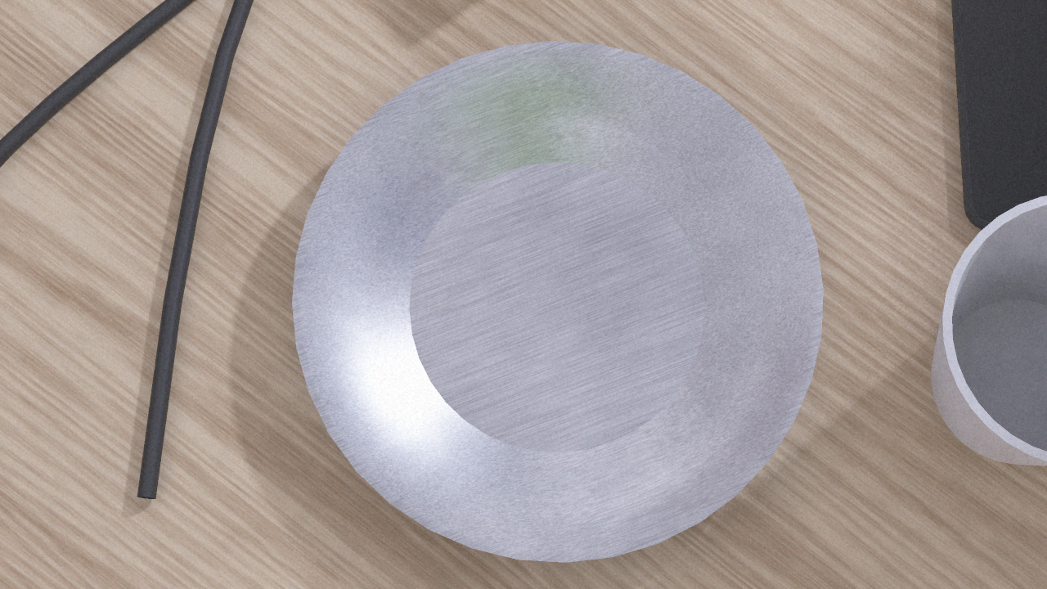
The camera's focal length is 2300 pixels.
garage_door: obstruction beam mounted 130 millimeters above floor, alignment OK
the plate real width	186 millimeters
